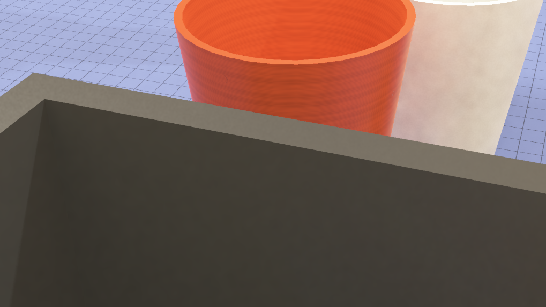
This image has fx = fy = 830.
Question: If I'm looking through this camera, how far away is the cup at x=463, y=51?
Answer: Approx. 34.1 centimeters

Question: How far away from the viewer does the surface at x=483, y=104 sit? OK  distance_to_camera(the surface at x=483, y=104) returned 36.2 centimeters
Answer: 36.2 centimeters

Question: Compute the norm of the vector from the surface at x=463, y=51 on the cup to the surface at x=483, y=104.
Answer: Approx. 3.2 centimeters

